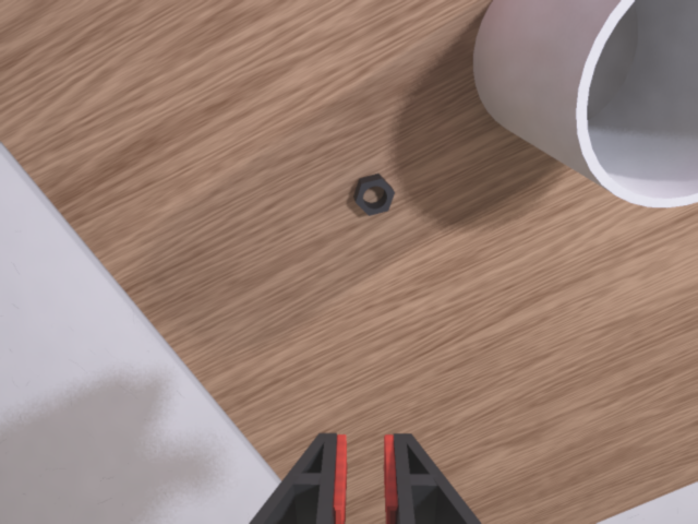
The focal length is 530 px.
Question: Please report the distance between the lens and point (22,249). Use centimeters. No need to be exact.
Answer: 24

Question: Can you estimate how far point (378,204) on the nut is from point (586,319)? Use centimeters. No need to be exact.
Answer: 14

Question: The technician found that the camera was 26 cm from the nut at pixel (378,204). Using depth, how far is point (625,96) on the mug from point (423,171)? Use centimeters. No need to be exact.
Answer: 10

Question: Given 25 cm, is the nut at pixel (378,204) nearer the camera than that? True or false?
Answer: false

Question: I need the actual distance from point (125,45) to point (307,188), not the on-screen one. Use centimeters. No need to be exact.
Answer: 10

